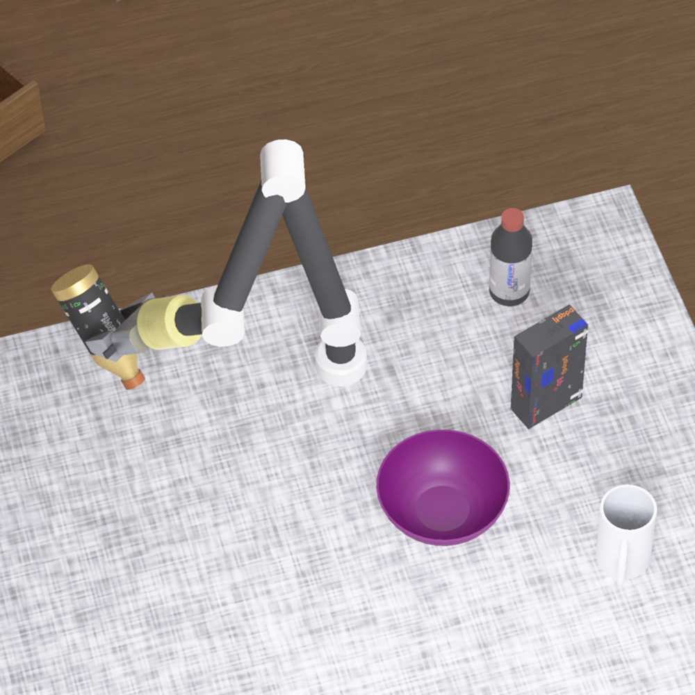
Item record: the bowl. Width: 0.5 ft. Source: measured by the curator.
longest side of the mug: 0.4 ft.
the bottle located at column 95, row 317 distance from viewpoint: 10.7 ft.
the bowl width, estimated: 0.5 ft.
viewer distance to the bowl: 10.8 ft.
